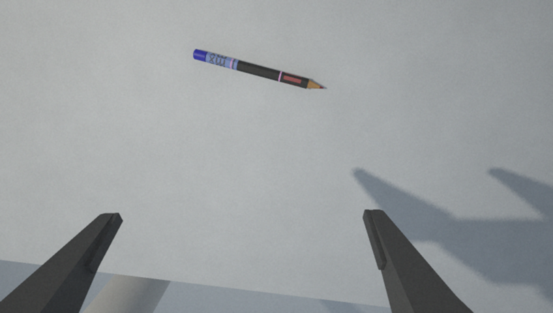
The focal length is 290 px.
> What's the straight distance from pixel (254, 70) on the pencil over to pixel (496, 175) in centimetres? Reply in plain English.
About 26.5 centimeters apart.
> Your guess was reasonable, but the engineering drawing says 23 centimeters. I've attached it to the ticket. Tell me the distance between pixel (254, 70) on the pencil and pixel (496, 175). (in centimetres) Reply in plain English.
23 centimeters
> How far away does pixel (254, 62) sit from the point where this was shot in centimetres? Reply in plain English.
That's 23.8 centimeters.
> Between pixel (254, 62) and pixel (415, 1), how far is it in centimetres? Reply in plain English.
I get 12.8 centimeters.
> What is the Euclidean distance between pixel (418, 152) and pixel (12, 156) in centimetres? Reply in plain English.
40 centimeters
